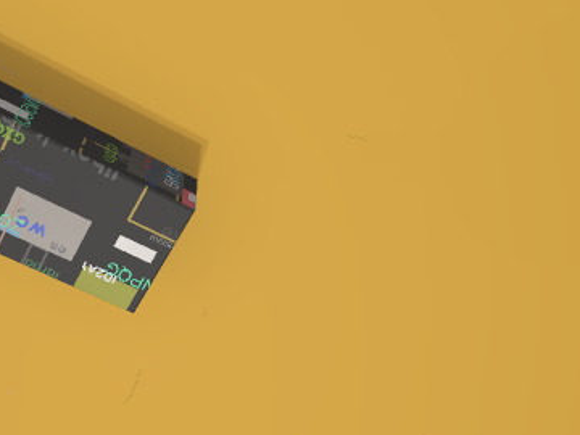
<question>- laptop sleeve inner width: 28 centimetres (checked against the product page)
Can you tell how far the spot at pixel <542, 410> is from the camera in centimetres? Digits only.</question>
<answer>37.1</answer>
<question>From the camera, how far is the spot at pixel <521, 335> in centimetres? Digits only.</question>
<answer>35.2</answer>
